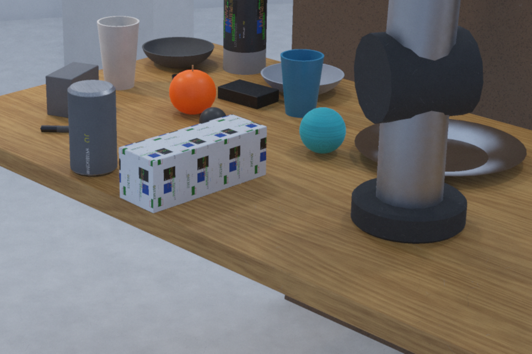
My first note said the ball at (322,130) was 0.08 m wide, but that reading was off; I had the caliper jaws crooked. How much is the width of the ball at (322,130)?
roughly 0.07 m
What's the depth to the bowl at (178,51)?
roughly 2.21 m
